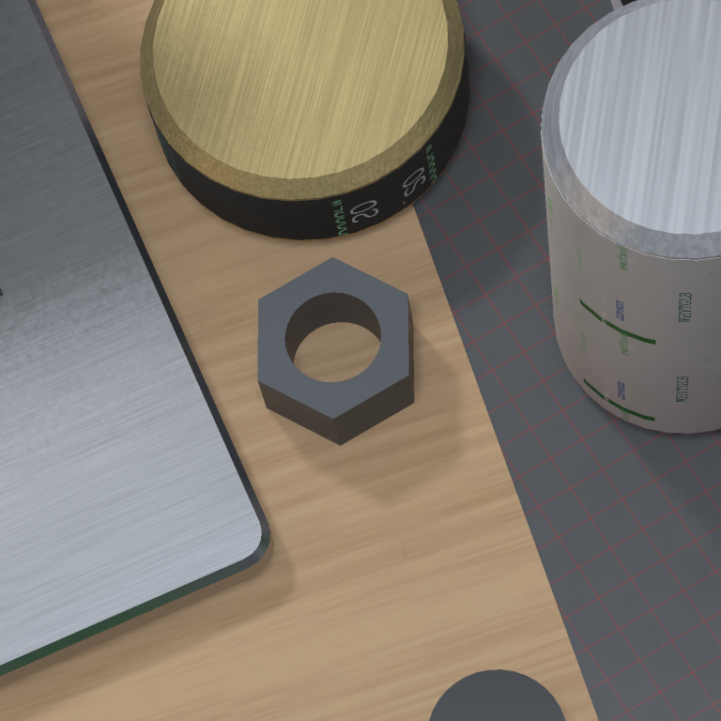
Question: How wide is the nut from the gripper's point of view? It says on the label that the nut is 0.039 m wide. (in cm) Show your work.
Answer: Actual size: about 3.9 cm (from the question)
There's nothing to calculate: the width is 3.9 cm.
